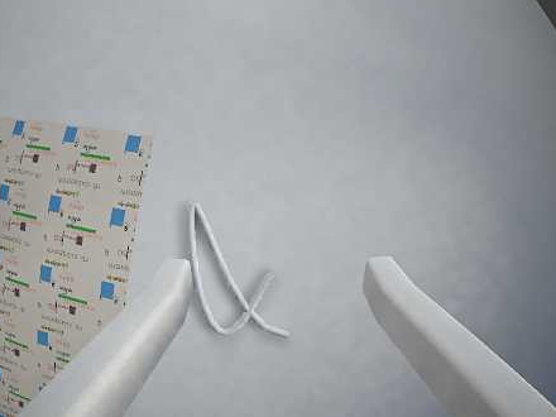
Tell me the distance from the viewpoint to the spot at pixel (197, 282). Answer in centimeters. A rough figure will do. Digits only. 20
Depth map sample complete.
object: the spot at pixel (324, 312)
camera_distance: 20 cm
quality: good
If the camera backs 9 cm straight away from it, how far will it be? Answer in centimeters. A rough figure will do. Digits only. 29
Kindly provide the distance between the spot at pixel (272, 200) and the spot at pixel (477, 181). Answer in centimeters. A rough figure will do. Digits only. 17
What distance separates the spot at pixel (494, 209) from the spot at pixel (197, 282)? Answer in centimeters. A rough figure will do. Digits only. 24
